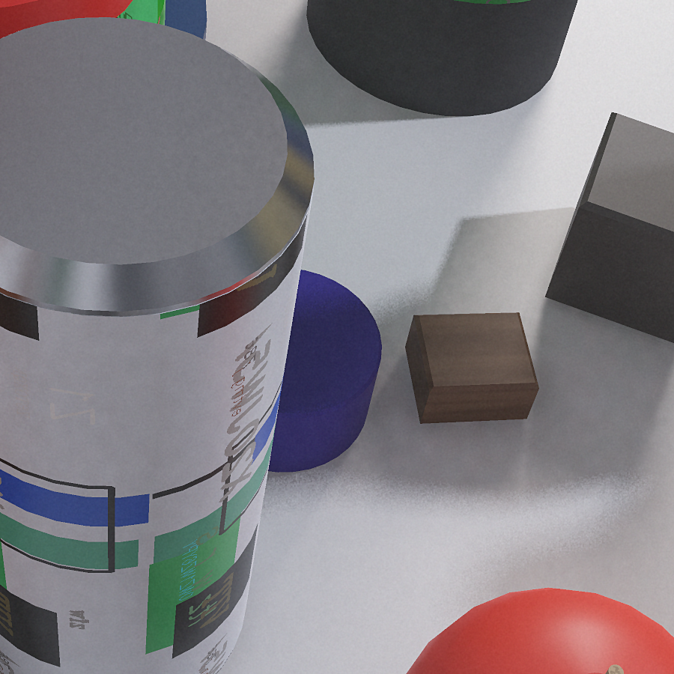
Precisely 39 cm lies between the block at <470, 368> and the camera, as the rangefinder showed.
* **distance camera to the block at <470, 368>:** 39 cm.
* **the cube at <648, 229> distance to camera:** 40 cm.
